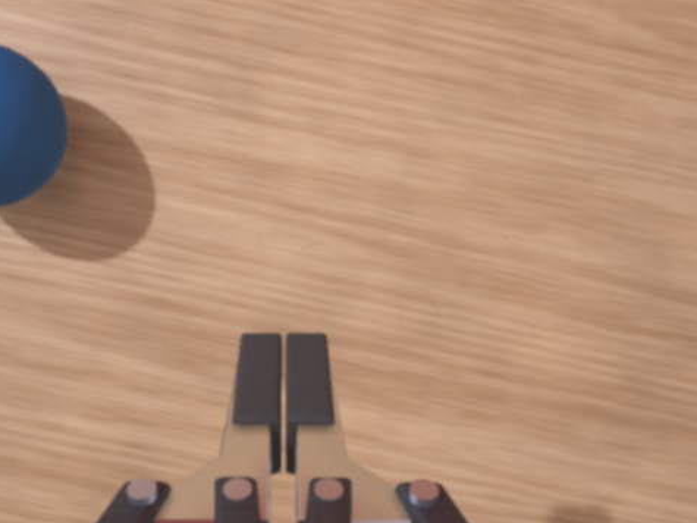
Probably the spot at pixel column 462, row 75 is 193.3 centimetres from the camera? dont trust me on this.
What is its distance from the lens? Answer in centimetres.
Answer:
31.4 centimetres.
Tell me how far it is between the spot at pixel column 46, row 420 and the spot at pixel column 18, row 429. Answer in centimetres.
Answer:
1.3 centimetres.
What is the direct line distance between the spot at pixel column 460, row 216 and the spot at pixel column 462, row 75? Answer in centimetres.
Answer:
6.2 centimetres.
